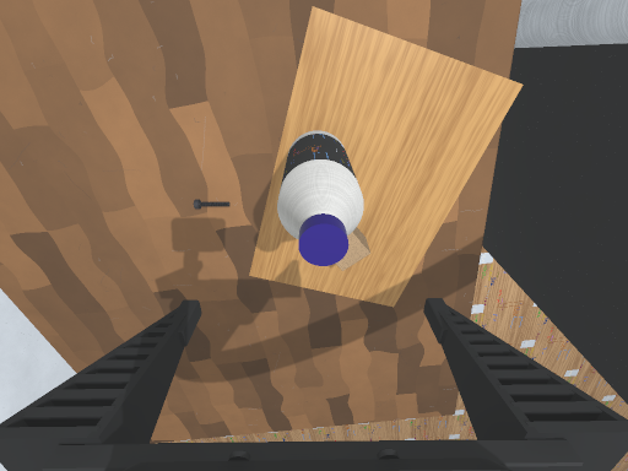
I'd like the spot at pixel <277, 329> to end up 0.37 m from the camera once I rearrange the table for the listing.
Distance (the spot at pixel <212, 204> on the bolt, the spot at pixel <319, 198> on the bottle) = 0.19 m
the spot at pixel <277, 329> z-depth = 0.46 m
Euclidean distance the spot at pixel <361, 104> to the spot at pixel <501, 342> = 0.25 m
